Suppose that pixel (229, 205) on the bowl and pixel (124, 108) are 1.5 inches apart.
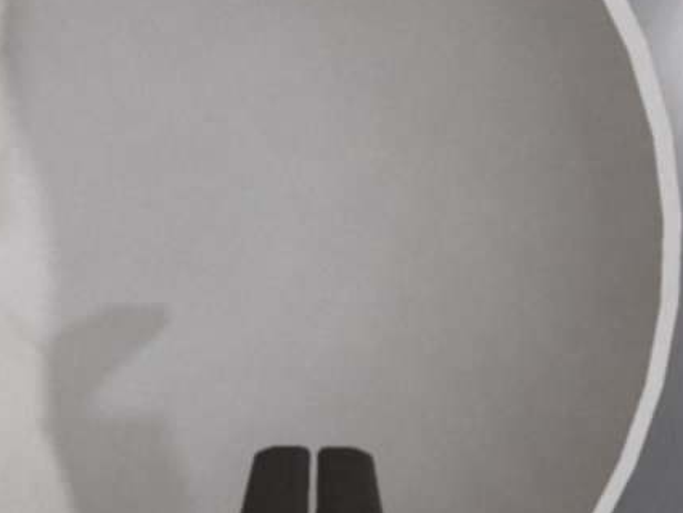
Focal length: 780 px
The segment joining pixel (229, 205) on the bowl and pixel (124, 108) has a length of 1.5 inches.
